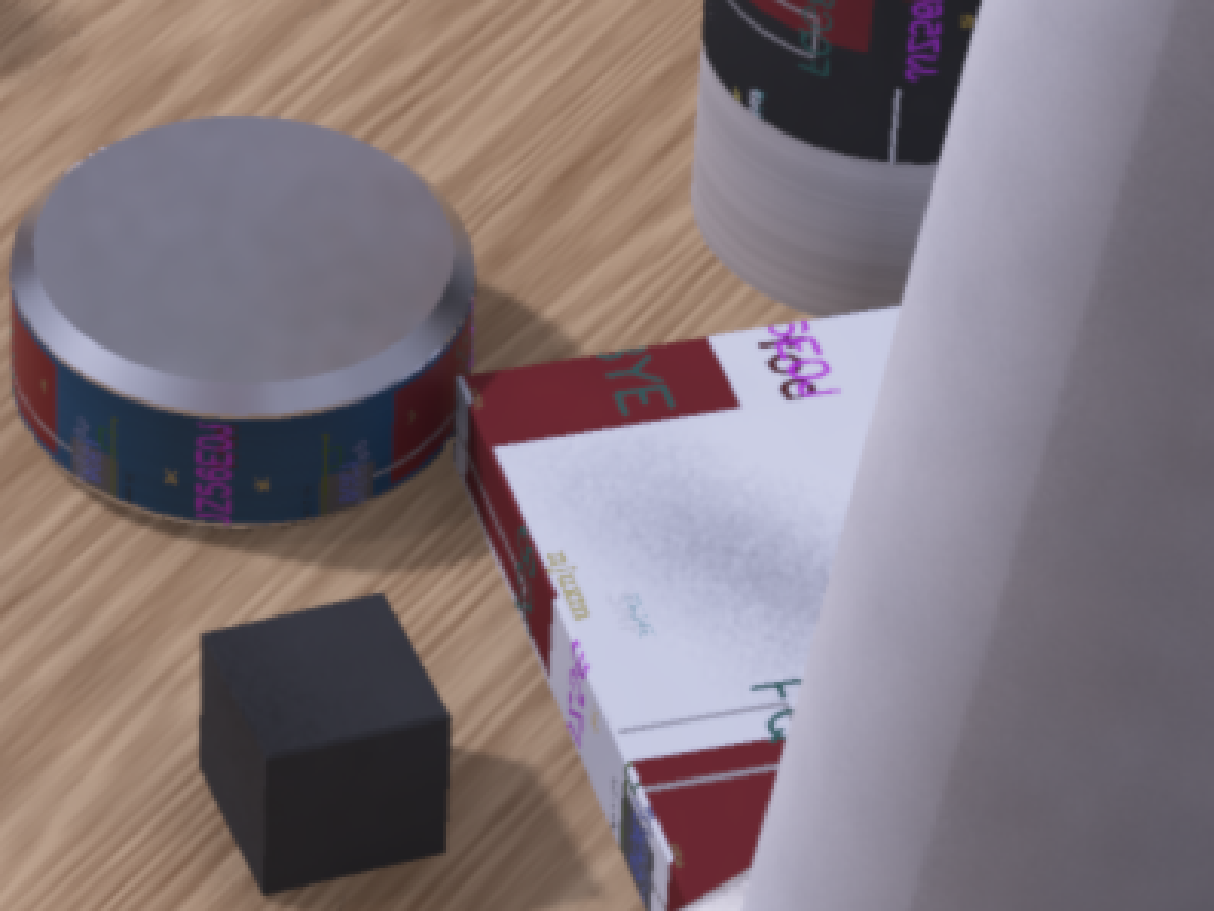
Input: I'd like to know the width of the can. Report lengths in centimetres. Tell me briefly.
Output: 8.3 cm
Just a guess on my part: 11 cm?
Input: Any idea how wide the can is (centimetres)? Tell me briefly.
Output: Close to 8.3 cm.
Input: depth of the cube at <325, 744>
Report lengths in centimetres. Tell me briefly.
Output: Somewhere near 118.5 cm.
